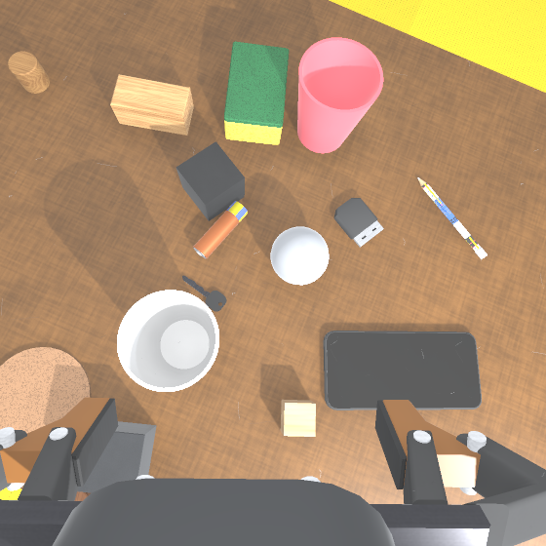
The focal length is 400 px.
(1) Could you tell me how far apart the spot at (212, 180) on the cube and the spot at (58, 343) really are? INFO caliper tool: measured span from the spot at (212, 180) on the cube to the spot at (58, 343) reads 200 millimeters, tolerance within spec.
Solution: 200 millimeters.
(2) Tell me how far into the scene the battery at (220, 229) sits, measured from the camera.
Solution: 376 millimeters.
